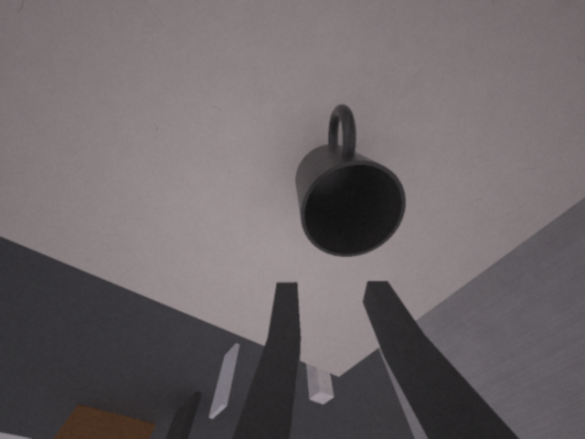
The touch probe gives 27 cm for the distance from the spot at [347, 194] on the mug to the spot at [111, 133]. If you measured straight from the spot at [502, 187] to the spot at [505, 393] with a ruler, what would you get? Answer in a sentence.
It comes to 39 cm.
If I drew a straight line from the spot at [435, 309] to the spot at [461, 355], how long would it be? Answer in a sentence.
It comes to 11 cm.
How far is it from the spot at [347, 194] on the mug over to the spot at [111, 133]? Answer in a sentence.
It comes to 27 cm.
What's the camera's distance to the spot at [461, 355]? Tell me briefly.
46 cm.
